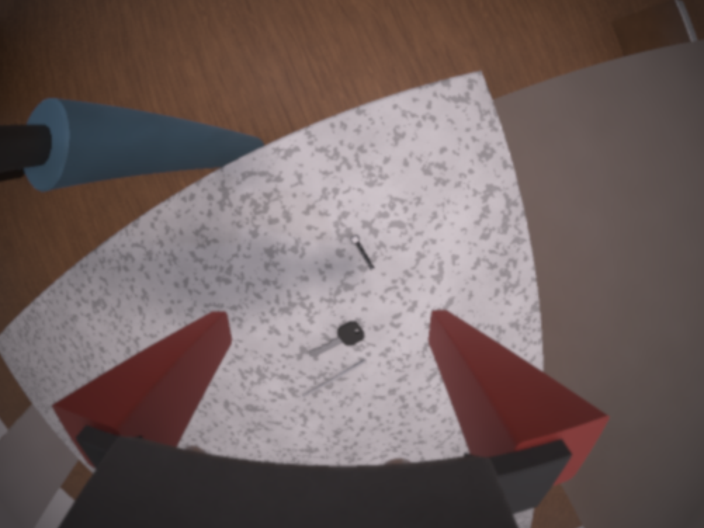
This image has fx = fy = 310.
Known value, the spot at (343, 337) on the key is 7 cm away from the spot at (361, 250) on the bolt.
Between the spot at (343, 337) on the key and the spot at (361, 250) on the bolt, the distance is 7 cm.
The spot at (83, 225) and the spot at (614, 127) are 150 cm apart.
